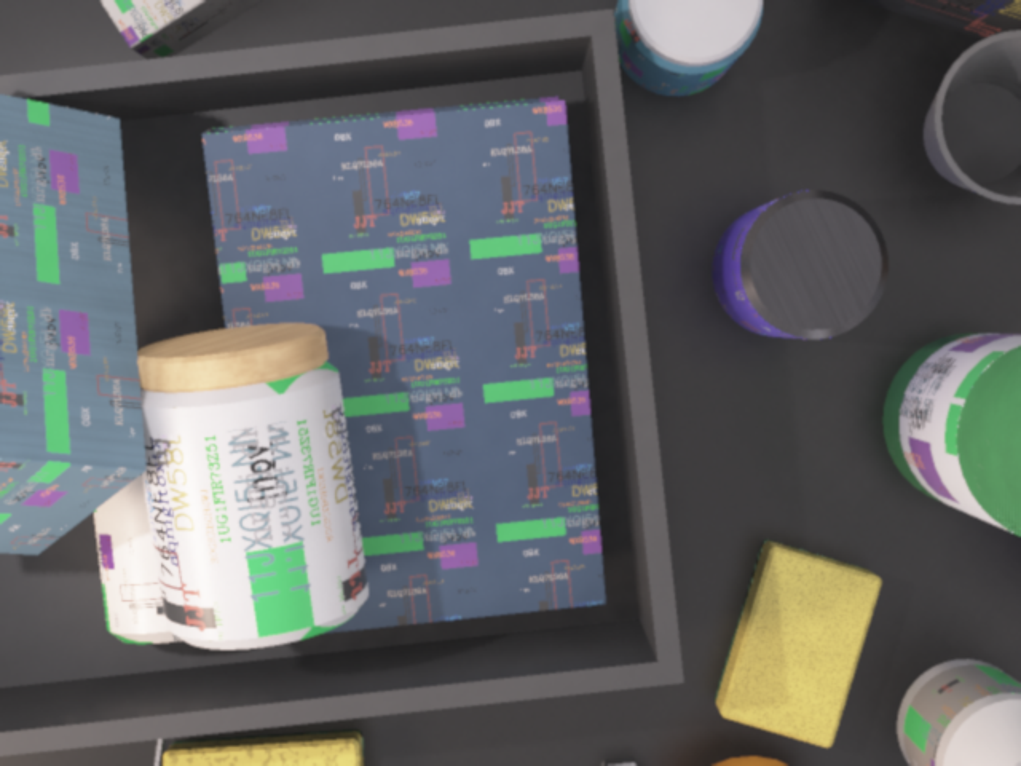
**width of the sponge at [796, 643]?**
Close to 6.1 cm.

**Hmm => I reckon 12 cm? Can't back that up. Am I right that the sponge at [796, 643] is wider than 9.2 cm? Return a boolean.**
false

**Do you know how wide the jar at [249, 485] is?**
Close to 8.7 cm.

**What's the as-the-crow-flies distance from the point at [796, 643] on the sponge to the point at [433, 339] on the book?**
About 24 cm apart.

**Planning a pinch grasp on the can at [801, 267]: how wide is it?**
Maybe 6.4 cm.

